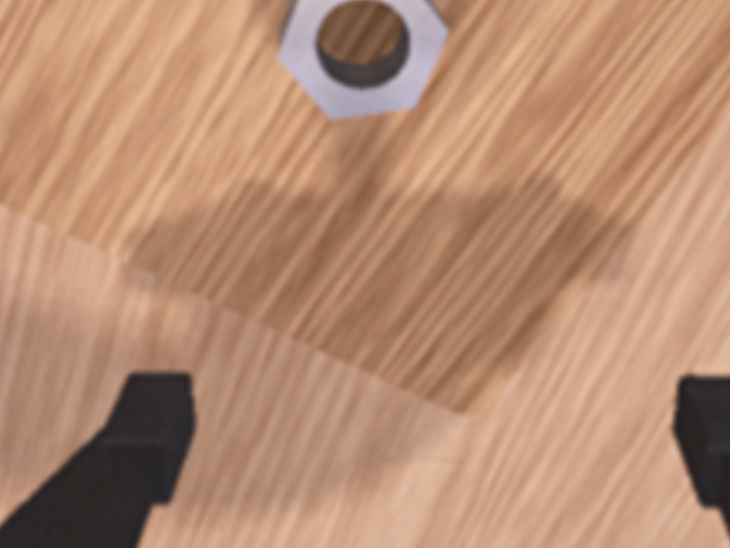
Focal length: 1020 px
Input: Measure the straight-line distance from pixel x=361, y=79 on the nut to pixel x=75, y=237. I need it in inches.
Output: 3.9
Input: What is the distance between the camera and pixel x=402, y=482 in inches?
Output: 14.3
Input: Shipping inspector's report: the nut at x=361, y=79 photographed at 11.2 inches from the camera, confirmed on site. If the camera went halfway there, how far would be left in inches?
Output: 5.6
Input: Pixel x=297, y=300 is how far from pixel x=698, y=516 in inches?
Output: 7.3
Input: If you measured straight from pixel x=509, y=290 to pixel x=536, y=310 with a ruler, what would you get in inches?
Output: 0.5
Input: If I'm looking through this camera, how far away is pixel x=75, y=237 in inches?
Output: 12.5
